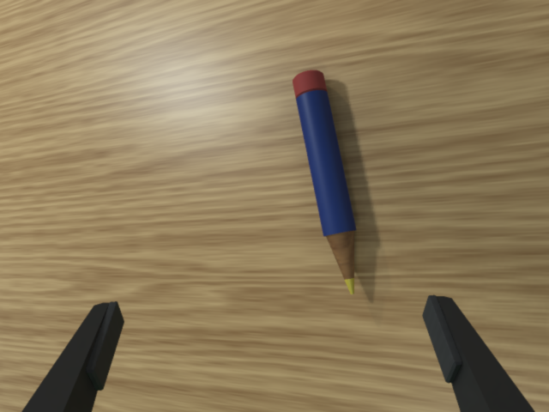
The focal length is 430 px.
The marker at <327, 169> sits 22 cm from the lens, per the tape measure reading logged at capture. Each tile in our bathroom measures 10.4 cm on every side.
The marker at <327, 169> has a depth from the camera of 22 cm.
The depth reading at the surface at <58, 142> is 32.5 cm.
